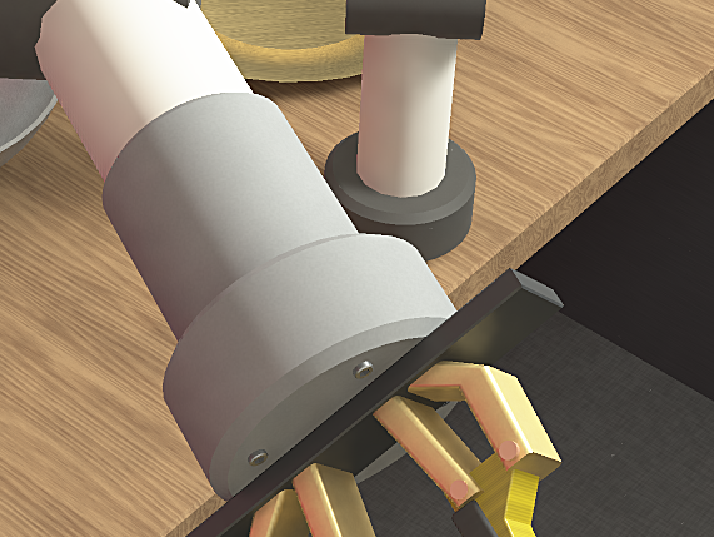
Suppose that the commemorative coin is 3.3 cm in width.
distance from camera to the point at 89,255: 110.3 cm.
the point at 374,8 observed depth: 100.4 cm.
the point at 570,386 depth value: 202 cm.
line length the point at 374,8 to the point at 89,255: 21 cm.
